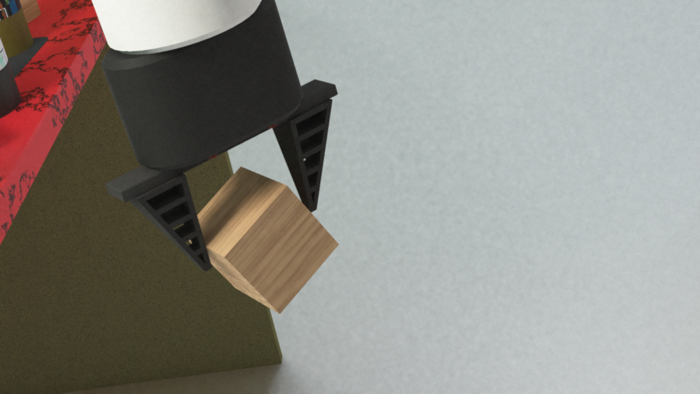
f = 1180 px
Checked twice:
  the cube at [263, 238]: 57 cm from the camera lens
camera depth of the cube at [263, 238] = 57 cm.
